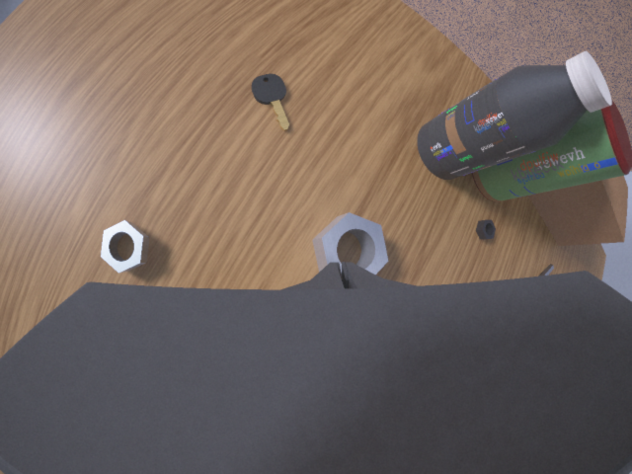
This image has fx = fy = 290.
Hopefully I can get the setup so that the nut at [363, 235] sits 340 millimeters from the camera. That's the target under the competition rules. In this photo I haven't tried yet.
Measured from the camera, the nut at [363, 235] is 179 millimeters away.
